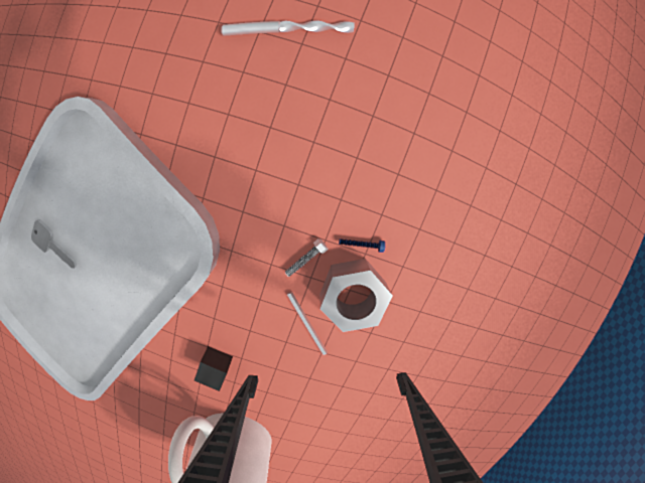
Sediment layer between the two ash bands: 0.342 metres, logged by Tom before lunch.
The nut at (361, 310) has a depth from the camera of 0.209 metres.
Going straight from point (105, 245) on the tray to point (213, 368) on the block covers 0.116 metres.
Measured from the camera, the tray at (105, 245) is 0.2 metres away.
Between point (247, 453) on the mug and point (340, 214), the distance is 0.195 metres.
